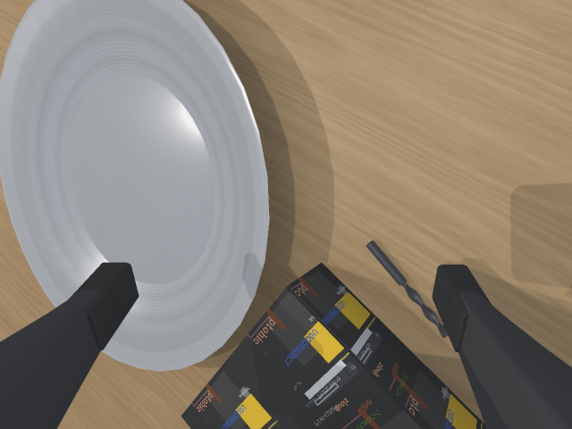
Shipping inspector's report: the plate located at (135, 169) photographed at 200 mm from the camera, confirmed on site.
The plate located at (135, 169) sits 200 mm from the camera.
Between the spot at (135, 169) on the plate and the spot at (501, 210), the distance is 171 mm.
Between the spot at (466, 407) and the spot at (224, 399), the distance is 97 mm.
